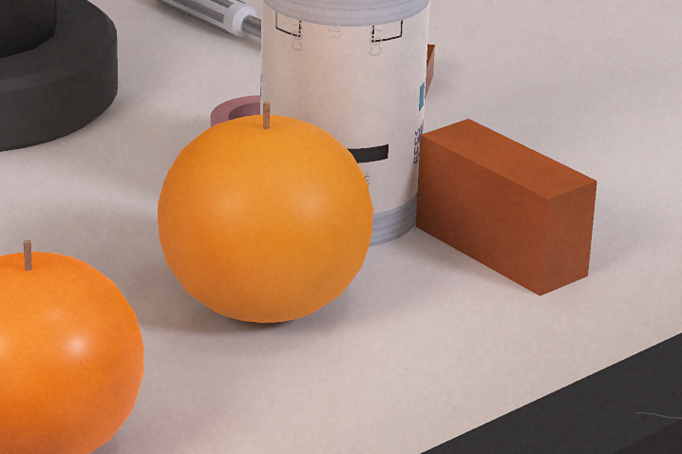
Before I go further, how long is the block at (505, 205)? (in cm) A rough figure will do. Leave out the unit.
8
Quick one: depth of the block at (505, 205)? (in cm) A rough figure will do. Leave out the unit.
76
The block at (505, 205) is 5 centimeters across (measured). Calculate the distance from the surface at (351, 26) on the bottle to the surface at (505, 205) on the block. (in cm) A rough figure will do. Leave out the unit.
9
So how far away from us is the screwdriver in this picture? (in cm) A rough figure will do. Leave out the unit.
101
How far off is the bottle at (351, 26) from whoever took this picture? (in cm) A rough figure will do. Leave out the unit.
75
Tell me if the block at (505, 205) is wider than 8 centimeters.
nope
